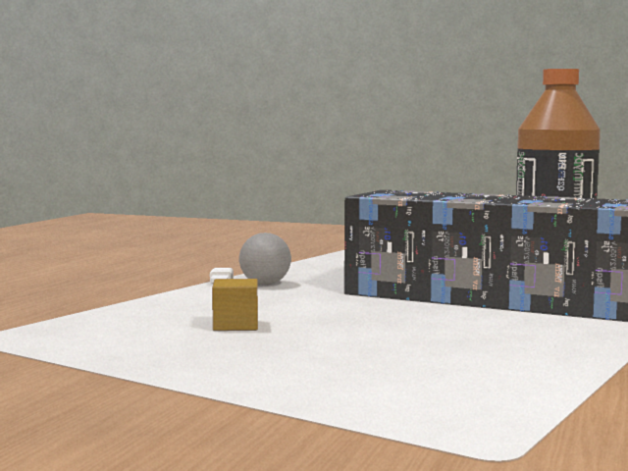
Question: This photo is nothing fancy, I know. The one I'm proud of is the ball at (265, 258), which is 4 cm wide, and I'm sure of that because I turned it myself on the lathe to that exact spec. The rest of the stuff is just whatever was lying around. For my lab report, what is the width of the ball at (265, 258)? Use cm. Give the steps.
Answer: Real size ≈ 4.0 cm (from the question)
So the width is 4.0 cm.
